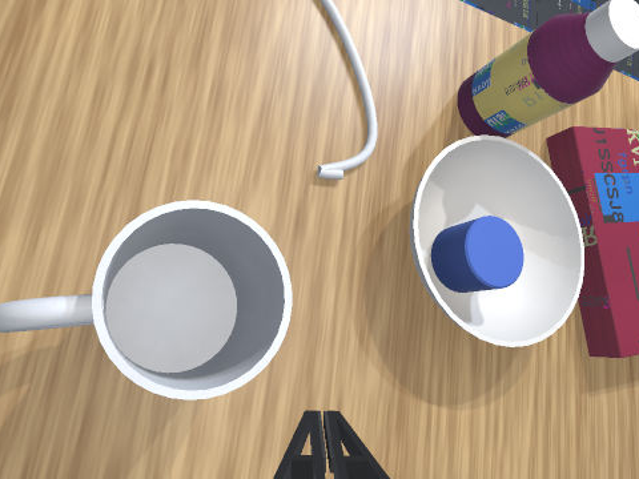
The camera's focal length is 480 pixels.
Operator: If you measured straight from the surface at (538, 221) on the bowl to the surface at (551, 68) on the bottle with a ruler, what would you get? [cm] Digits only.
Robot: 10
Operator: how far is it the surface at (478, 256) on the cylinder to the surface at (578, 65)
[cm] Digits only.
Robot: 11.5
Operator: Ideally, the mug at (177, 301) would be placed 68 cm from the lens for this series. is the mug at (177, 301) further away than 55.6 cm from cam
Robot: No
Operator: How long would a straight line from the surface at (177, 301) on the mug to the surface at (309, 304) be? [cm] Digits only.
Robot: 7.3
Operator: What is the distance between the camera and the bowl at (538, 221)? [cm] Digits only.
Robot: 32.4
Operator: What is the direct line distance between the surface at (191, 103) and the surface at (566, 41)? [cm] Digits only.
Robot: 20.6
